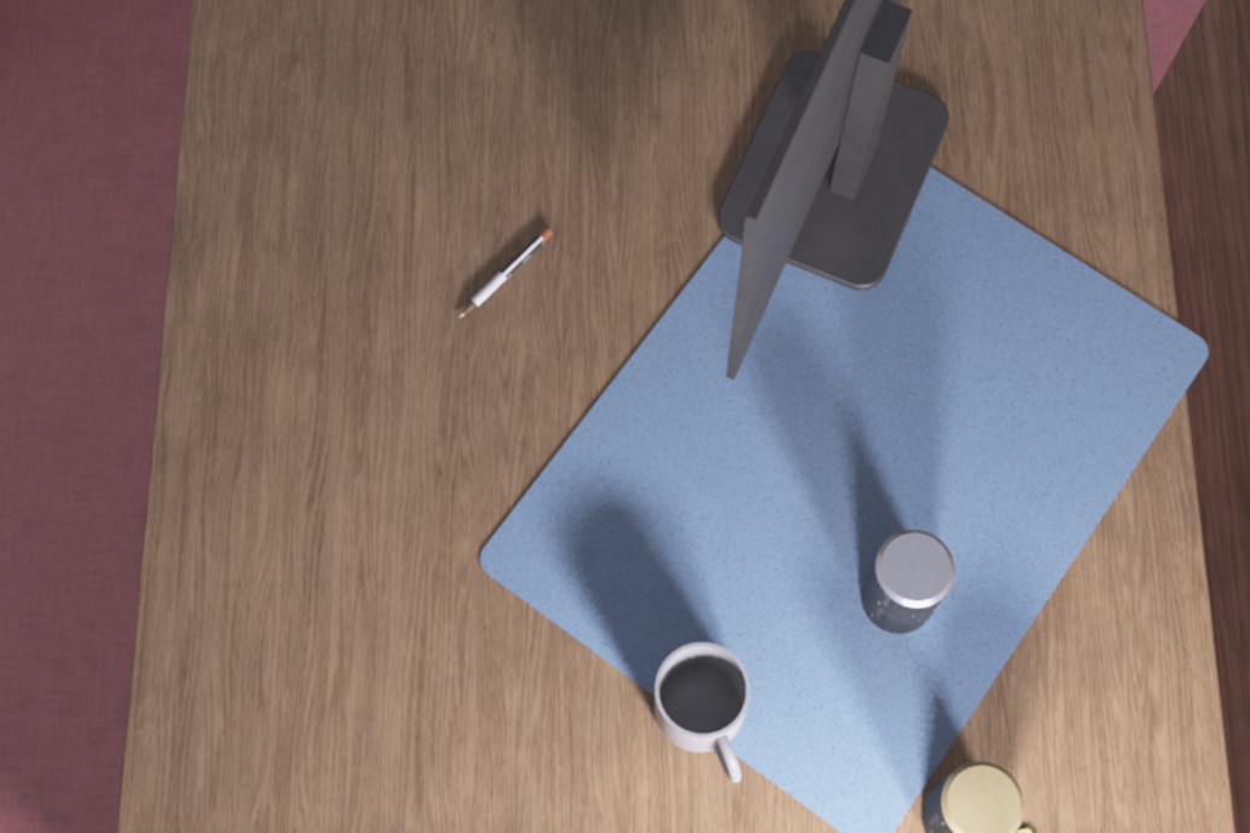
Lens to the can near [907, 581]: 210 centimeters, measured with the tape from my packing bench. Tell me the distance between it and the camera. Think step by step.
Depth = 210.0 cm (your figure)
There's nothing to calculate: the depth is 210.0 cm.
